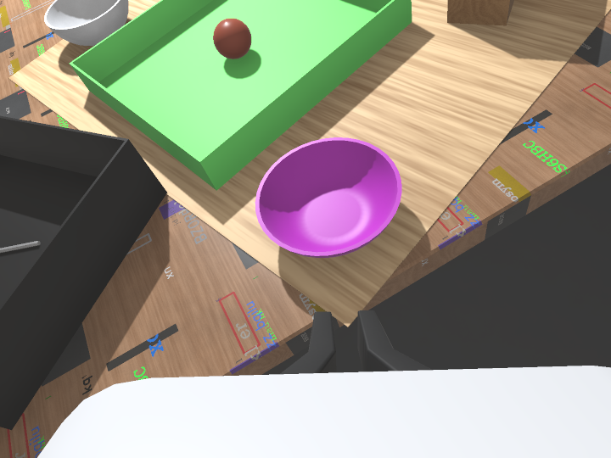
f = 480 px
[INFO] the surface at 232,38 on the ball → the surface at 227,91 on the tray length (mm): 51
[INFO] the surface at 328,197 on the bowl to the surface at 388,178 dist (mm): 50
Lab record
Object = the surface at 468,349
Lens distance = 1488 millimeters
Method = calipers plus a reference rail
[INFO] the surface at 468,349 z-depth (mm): 1488
